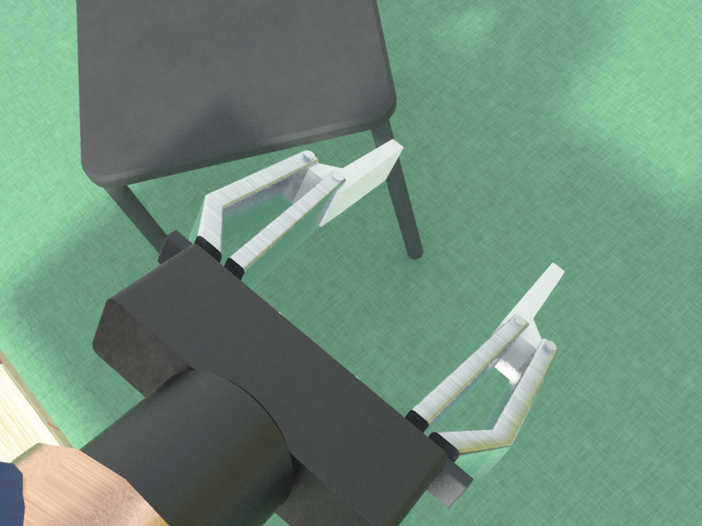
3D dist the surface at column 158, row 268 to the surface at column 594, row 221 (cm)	141
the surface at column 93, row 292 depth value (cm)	176
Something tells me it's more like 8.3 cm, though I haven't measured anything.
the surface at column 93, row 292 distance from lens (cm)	176
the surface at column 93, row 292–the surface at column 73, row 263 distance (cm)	7.7
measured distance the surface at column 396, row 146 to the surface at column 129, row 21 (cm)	107.9
